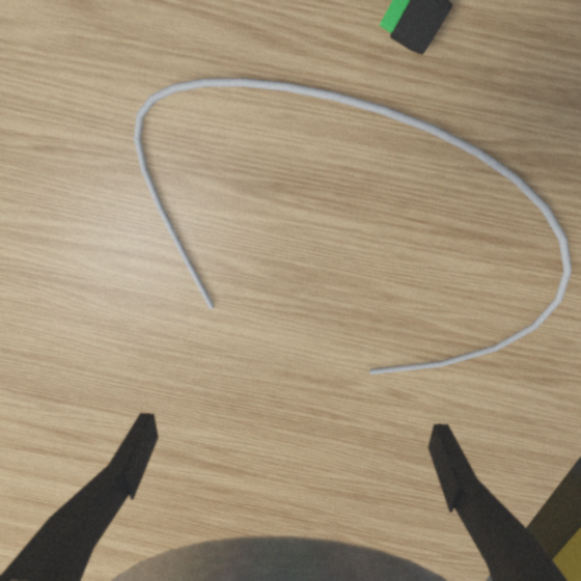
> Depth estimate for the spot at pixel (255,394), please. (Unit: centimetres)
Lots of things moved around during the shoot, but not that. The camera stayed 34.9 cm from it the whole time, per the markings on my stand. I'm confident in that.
34.9
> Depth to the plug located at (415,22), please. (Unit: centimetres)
20.5
